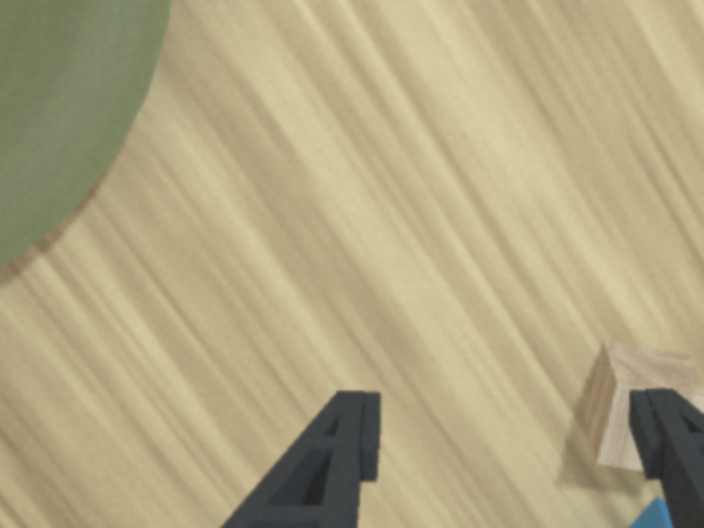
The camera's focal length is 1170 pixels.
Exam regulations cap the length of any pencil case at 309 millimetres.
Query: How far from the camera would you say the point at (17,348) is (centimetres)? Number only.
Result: 33.3
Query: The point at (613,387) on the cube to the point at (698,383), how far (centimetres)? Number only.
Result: 2.4
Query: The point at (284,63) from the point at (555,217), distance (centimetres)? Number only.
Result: 8.2
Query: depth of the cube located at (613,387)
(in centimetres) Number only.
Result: 30.4
